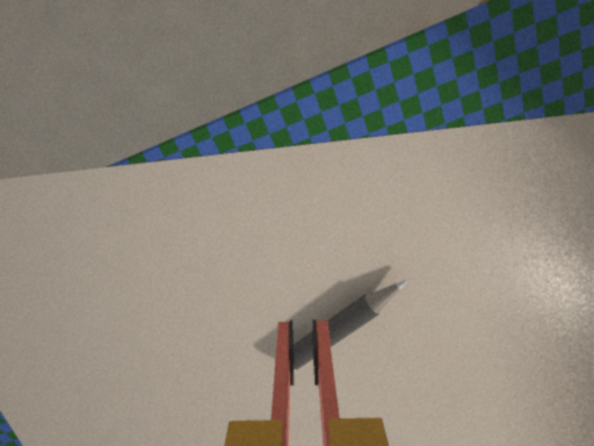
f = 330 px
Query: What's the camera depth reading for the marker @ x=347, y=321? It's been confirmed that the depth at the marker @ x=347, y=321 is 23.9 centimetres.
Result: 23.9 centimetres
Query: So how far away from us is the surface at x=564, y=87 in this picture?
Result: 19.4 centimetres
